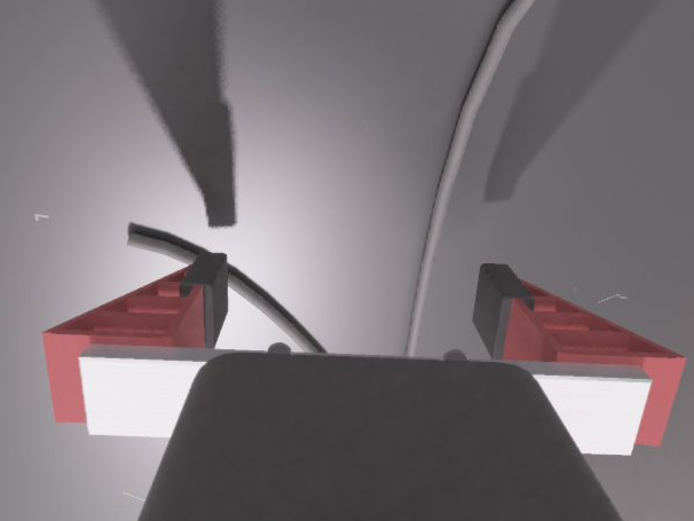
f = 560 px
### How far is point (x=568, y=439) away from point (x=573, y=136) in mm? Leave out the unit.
101

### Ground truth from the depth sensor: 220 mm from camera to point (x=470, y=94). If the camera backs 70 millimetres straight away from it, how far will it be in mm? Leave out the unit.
290

